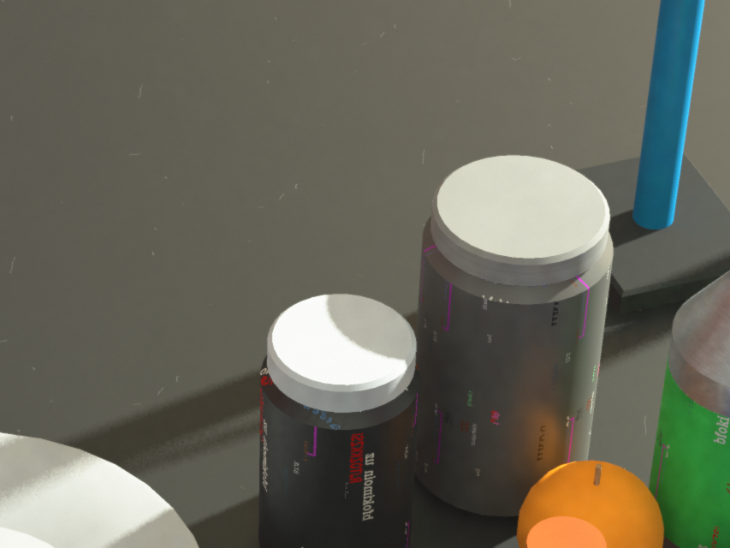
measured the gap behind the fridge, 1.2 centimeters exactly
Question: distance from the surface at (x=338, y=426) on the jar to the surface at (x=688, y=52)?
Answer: roughly 29.4 centimeters

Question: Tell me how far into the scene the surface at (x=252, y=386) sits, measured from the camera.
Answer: About 117.3 centimeters.

